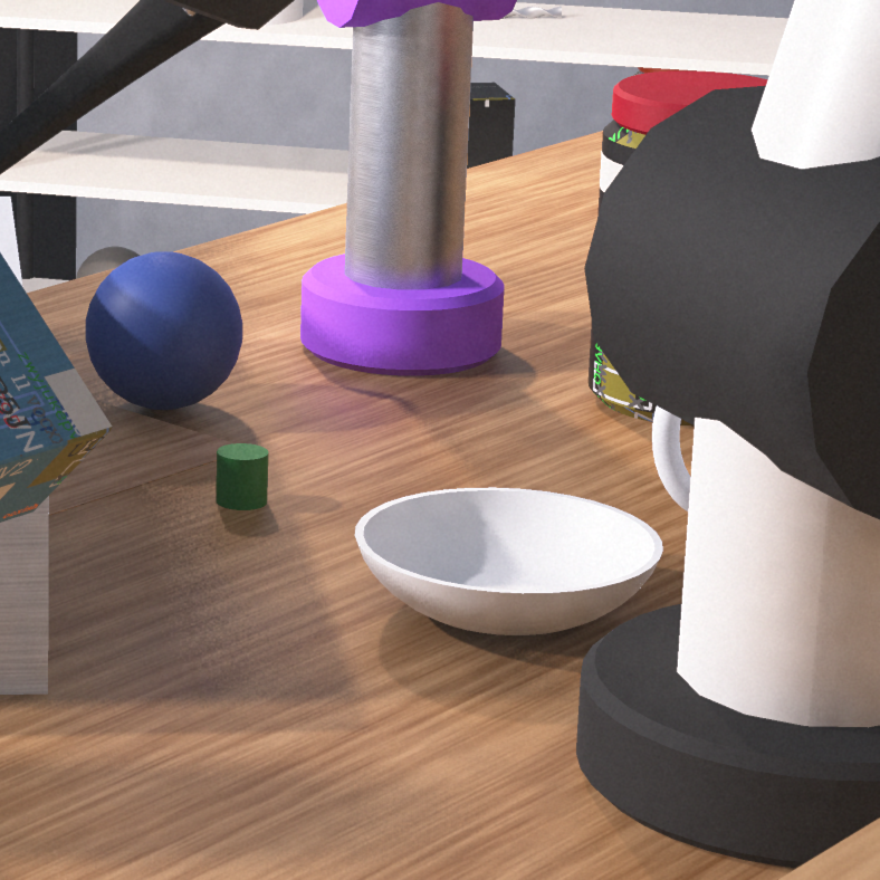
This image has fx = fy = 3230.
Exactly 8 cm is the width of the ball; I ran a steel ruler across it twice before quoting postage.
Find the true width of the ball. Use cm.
8 cm
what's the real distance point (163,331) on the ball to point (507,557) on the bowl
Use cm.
approximately 26 cm
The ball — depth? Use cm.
approximately 165 cm
